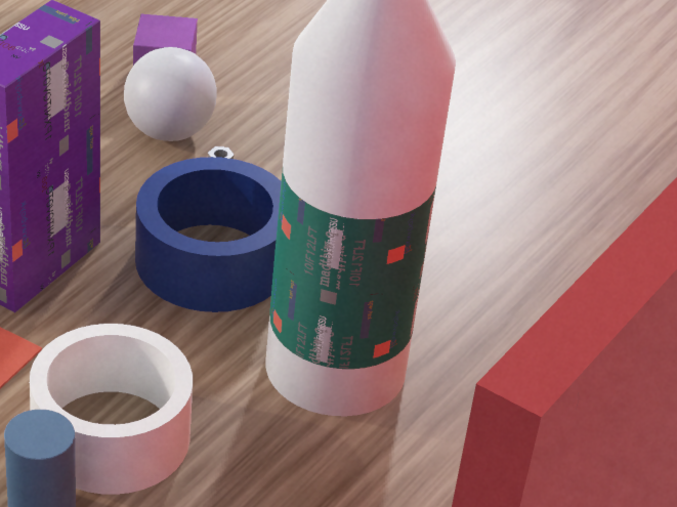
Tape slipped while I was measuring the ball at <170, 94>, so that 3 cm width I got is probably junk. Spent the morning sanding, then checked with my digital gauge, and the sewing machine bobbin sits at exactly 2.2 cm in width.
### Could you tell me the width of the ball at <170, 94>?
Roughly 6.5 cm.

